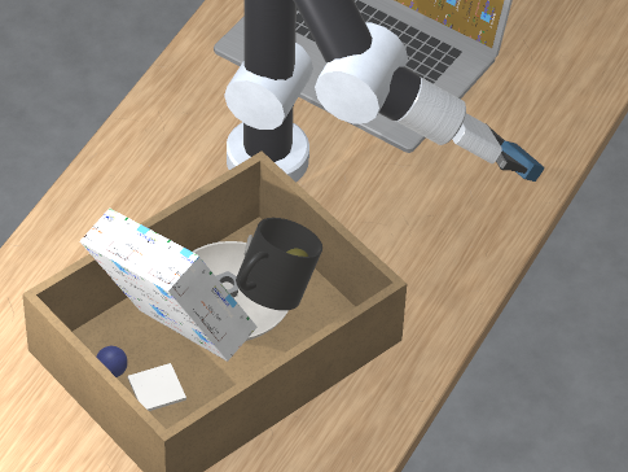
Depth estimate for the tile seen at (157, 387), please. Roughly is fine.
314 cm
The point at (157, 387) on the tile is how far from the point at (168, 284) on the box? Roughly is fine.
23 cm
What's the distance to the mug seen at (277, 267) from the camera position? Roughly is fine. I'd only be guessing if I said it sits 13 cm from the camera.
311 cm
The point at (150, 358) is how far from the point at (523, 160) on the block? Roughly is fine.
56 cm
